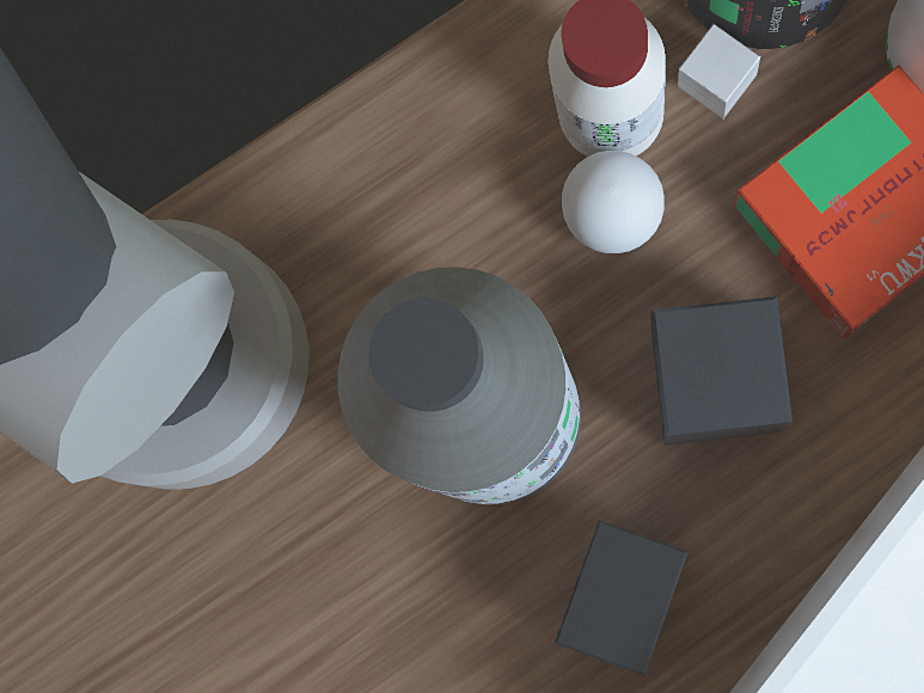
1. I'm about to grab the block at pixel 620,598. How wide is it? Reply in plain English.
Edge to edge, the block at pixel 620,598 spans 34 mm.
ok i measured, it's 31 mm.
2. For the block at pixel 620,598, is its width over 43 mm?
no
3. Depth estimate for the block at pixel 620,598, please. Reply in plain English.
The distance between the lens and the block at pixel 620,598 is 476 mm.
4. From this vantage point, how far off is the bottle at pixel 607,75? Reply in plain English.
The camera depth at the bottle at pixel 607,75 is 463 mm.
